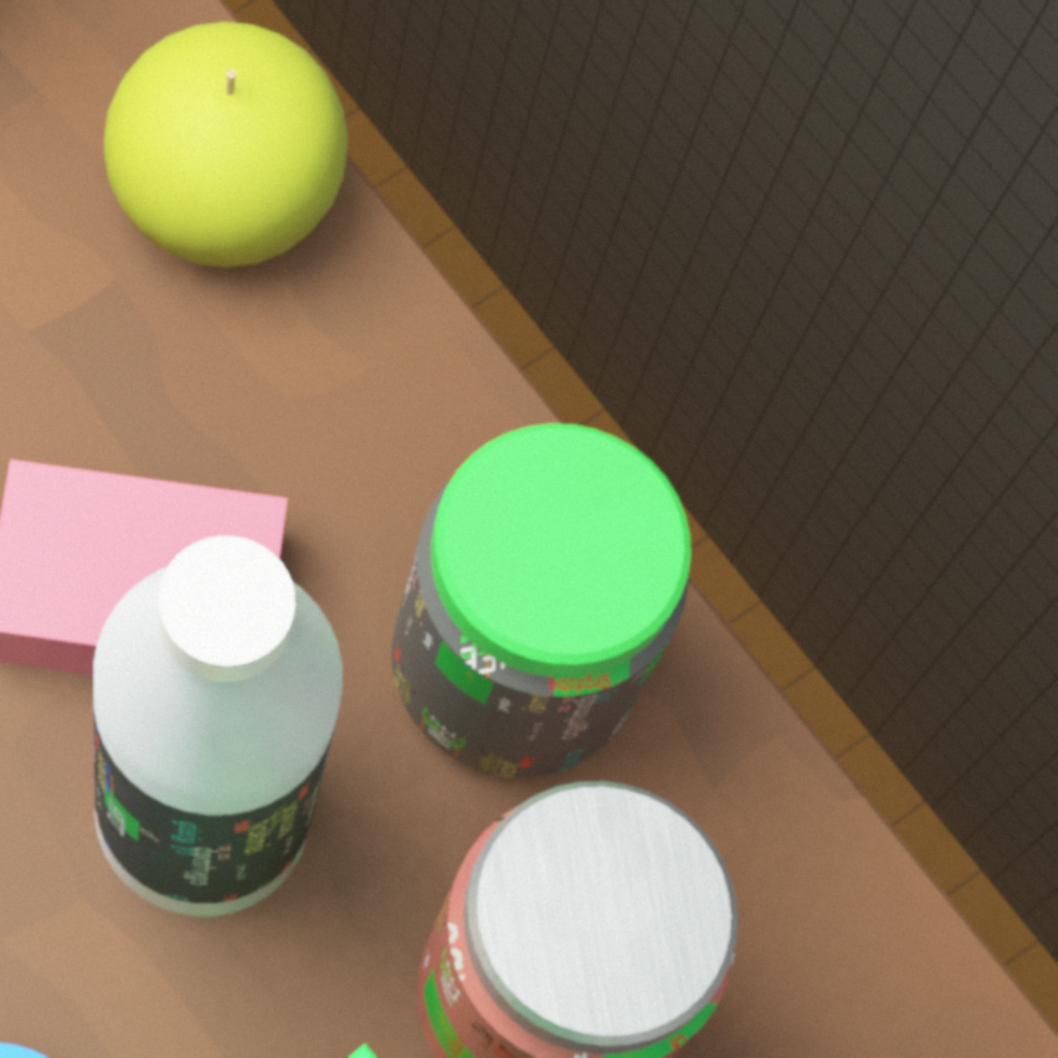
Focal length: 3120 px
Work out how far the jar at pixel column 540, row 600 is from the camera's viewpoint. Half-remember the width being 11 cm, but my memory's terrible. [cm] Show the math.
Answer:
Physical size ≈ 6.7 cm
Edge pixels: (420, 535), (655, 663)
Size in the image = √((655 − 420)² + (663 − 535)²) = 268 px
Distance = focal length × physical size ÷ size in the image = 3120 × 6.7 ÷ 268 = 78.0 cm
